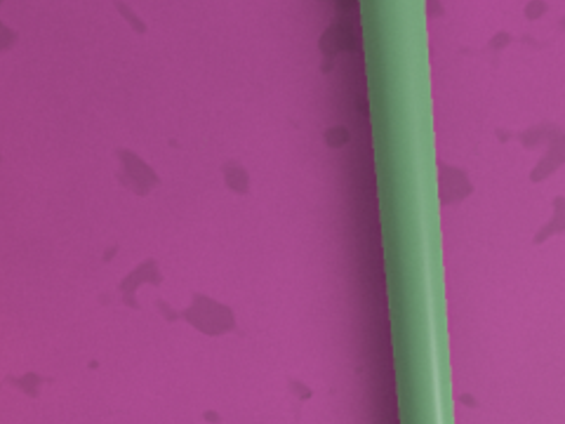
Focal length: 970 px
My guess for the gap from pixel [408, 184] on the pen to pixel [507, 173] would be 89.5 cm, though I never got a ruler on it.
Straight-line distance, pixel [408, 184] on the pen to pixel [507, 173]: 1.9 cm.
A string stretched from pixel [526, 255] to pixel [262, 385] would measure 4.7 cm.
